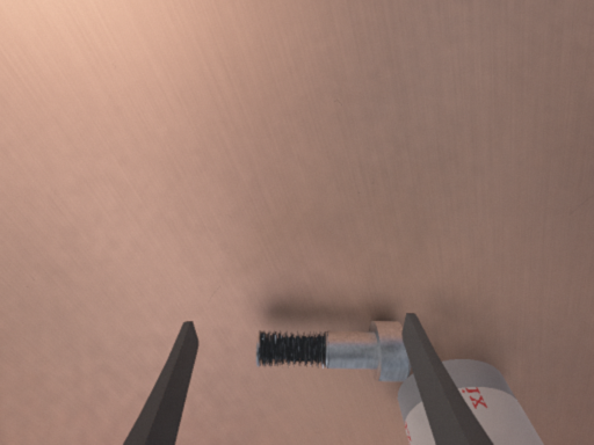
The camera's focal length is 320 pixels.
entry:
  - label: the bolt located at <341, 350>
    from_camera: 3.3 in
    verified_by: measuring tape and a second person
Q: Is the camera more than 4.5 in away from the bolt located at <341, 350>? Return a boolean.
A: false
